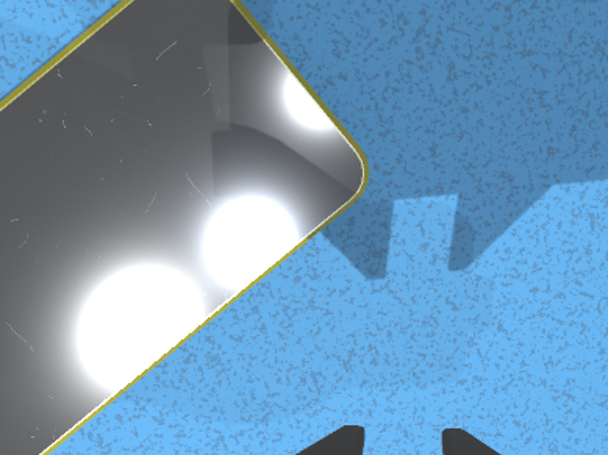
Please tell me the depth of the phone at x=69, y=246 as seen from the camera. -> The depth is 7.8 inches.
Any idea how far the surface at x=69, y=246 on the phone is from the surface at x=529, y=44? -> Approximately 5.3 inches.
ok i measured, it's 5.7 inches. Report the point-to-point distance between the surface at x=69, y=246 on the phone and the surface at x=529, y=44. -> No need to estimate: it's 5.7 inches.
